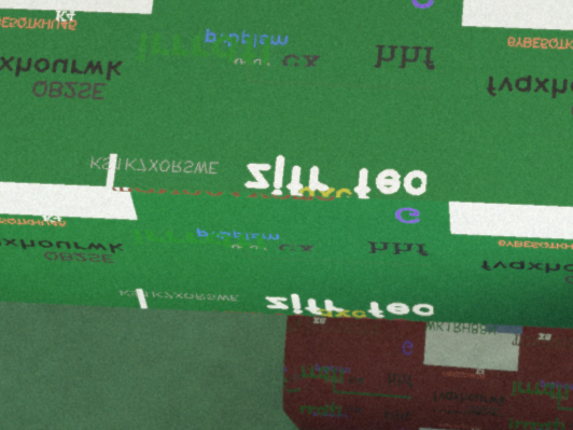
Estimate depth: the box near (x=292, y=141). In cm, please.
74.4 cm.
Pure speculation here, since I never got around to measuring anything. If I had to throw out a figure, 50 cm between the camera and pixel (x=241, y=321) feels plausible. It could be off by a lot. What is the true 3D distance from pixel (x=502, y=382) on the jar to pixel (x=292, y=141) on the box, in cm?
17.4 cm.
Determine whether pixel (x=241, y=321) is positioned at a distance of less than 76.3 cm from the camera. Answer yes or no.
No.
